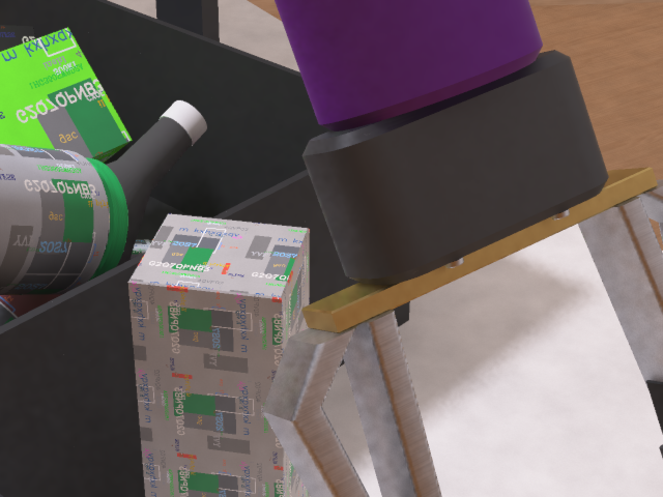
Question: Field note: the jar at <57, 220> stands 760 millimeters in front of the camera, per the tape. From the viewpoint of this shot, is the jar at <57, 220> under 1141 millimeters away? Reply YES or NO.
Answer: YES

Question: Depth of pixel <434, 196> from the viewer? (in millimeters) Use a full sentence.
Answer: Measured from the camera, pixel <434, 196> is 333 millimeters away.

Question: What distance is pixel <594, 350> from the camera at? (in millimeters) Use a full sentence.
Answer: In camera coordinates, pixel <594, 350> has a depth of 985 millimeters.

